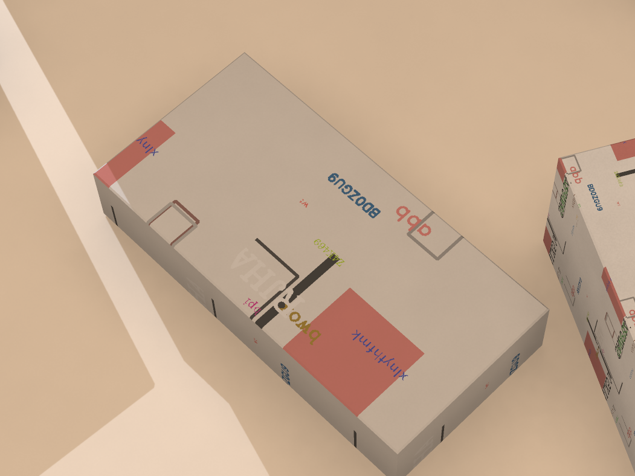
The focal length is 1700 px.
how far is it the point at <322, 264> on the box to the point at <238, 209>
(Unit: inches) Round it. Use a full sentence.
The Euclidean distance from the point at <322, 264> on the box to the point at <238, 209> measures 2 inches.

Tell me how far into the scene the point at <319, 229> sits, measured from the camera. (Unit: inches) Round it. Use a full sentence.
The z-distance from the camera to the point at <319, 229> is 29 inches.

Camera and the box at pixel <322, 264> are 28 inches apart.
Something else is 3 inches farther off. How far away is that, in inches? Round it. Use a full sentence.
That comes to 31 inches.

